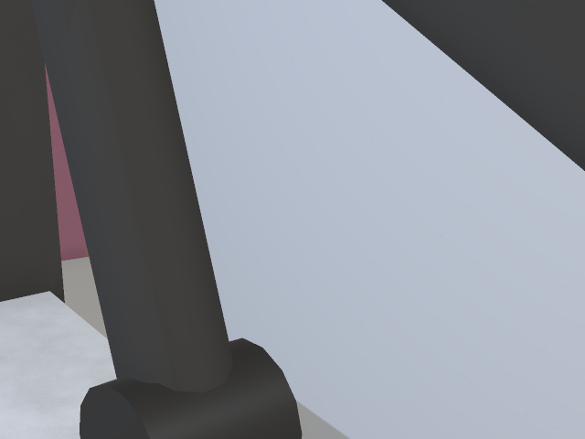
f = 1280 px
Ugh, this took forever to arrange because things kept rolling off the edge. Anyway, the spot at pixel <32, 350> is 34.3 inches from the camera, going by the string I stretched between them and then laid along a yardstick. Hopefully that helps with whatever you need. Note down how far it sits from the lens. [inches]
34.3 inches.

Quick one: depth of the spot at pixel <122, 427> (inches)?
Approx. 19.5 inches.

